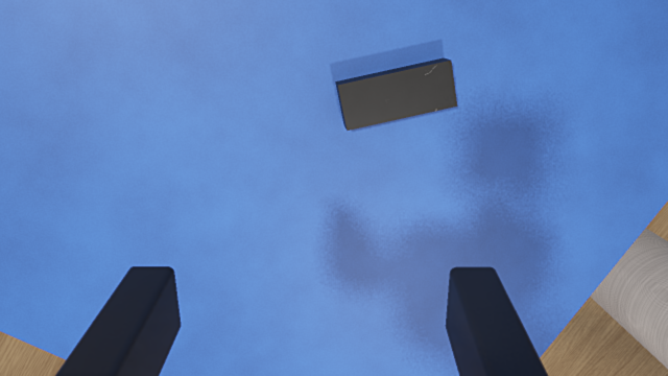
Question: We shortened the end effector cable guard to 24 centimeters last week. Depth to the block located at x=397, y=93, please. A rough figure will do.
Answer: 30 centimeters

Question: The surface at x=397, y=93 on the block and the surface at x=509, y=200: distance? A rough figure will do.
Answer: 10 centimeters

